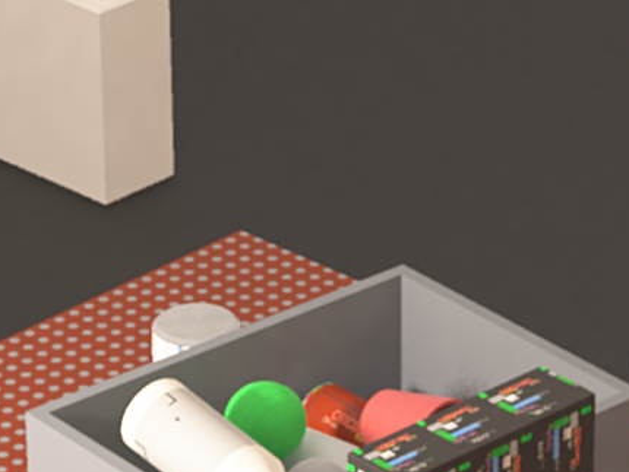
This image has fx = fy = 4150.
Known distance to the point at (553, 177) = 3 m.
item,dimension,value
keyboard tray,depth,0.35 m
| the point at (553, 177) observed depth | 3 m |
